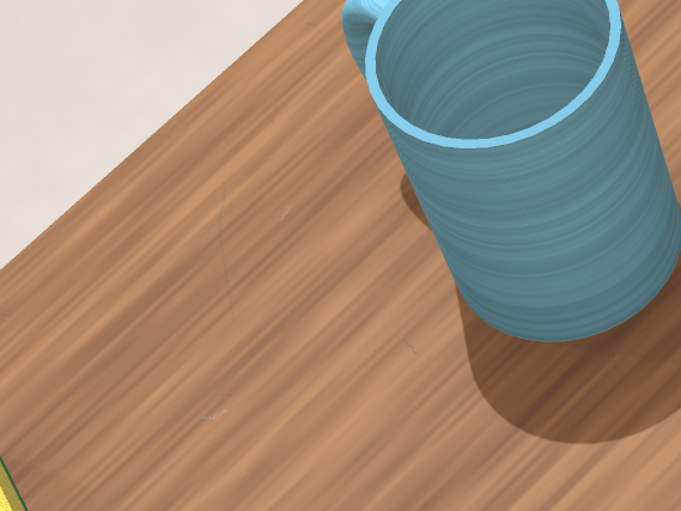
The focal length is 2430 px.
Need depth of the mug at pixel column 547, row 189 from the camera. Somewhere near 67.1 cm.
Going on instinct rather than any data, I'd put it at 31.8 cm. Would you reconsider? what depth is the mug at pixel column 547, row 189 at Roughly 67.1 cm.
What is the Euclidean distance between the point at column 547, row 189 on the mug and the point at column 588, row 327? Just about 7.1 cm.
